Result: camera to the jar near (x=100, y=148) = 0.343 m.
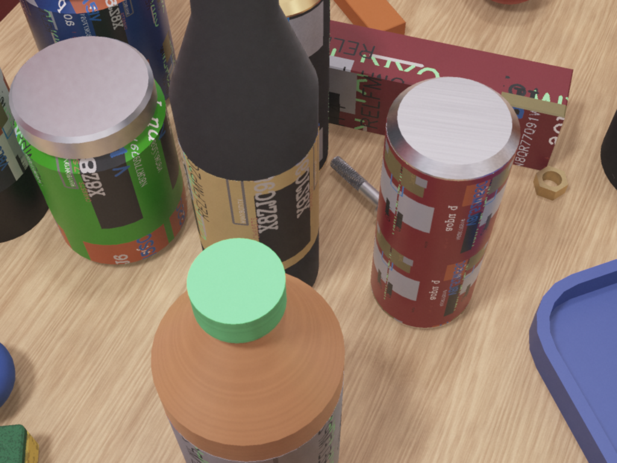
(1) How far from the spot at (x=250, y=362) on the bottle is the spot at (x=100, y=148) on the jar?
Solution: I get 0.138 m.
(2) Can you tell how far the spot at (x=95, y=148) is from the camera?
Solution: Depth: 0.342 m.
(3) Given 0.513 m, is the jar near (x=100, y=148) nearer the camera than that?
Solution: Yep.
